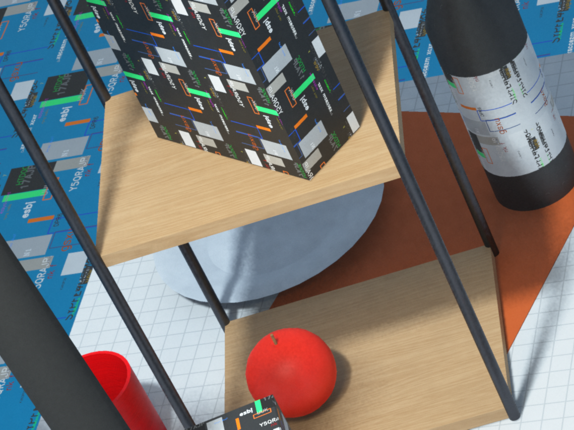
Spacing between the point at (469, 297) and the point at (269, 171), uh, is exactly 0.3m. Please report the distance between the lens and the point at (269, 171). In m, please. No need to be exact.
roughly 1.9m
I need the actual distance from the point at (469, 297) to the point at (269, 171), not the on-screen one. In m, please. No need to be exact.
0.3m
